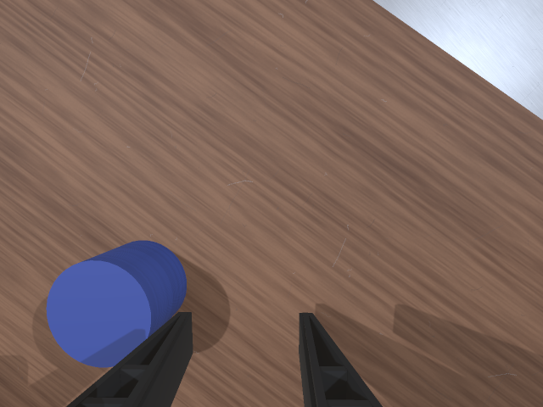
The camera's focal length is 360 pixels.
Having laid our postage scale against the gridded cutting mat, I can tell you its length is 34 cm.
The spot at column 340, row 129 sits 17.3 cm from the camera.
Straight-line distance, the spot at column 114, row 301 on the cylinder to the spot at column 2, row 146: 11.7 cm.
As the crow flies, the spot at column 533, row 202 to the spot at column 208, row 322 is 16.9 cm.
